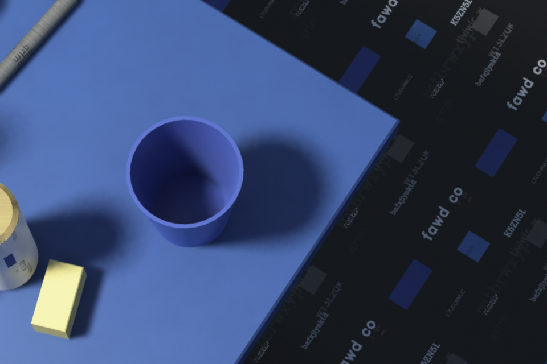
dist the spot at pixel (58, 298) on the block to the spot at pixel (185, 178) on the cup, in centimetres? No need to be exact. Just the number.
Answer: 14
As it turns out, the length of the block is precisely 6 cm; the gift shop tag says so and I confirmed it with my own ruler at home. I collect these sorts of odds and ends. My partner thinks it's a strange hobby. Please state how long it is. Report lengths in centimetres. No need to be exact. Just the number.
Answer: 6
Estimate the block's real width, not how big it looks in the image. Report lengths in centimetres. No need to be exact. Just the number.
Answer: 3
